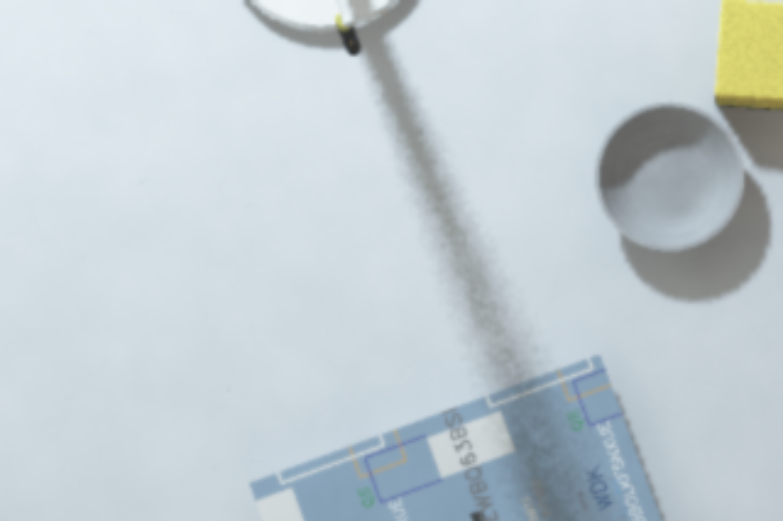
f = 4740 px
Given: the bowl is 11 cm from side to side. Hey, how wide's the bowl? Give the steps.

Real size = 11.0 cm (as stated)
There's nothing to calculate: the width is 11.0 cm.
